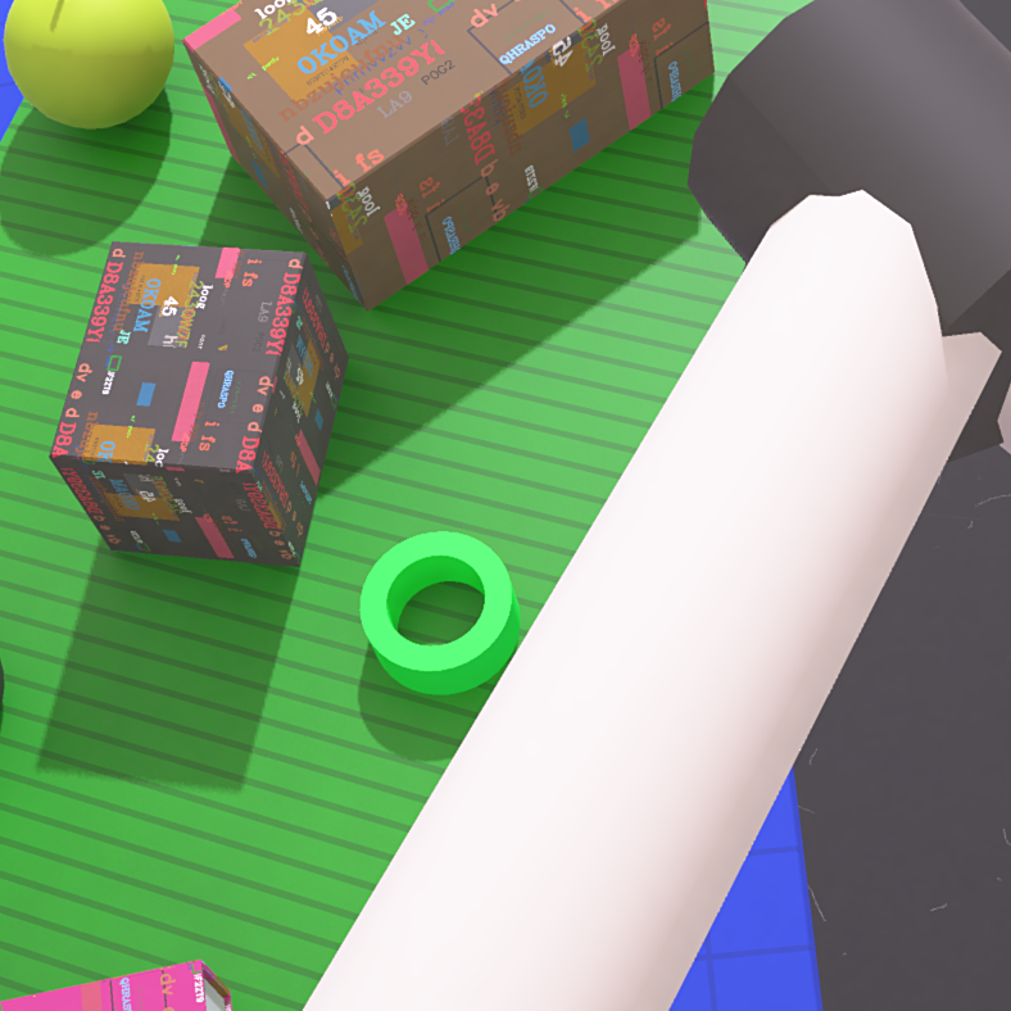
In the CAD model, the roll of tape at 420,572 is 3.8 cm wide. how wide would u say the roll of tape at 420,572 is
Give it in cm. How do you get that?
Actual size = 3.8 cm (given)
So the width is 3.8 cm.
